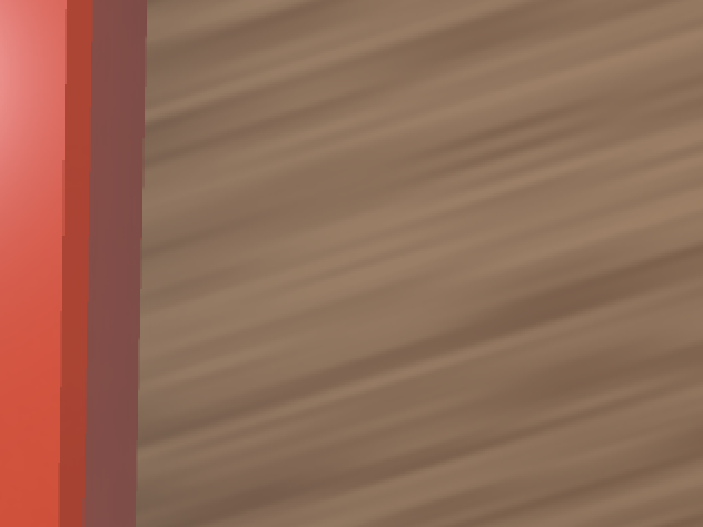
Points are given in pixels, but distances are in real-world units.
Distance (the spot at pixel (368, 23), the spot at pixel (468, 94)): 10mm
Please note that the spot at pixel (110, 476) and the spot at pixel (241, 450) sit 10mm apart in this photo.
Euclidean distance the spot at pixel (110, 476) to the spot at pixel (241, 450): 10mm
